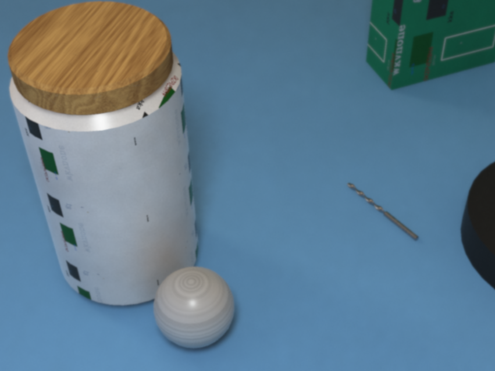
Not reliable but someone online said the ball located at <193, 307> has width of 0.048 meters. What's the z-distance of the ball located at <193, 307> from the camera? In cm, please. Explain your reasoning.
True size ≈ 4.2 cm
Edge pixels: (165, 335), (222, 278)
Size in pixels = √((222 - 165)² + (335 - 278)²) = 81 px
Focal length ≈ 780 px
Depth = focal length · true size / size in pixels = 780 · 4.2 / 81 = 40.4 cm
